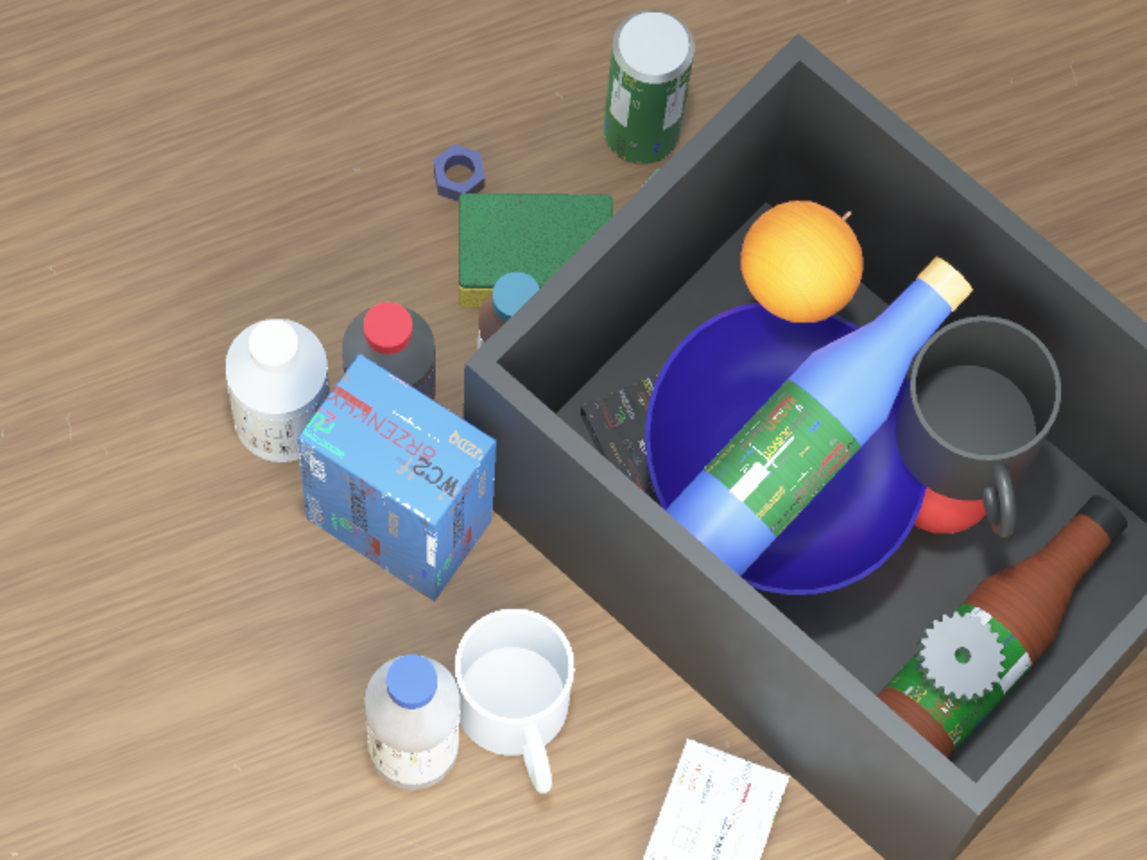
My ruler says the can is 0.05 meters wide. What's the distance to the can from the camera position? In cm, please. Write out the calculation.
True size = 5.0 cm (given)
Opposite edges: (609, 81), (687, 92)
Size in pixels = sqrt((687 - 609)**2 + (92 - 81)**2) = 79 px
Focal length ~ 3300 px
Distance from the camera = focal length * true size / size in pixels = 3300 * 5.0 / 79 = 208.9 cm
